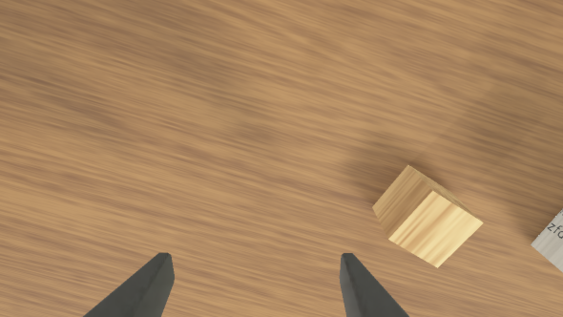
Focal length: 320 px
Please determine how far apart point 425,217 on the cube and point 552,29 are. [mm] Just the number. 90
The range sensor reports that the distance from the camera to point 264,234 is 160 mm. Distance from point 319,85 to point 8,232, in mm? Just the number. 173
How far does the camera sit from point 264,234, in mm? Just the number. 160
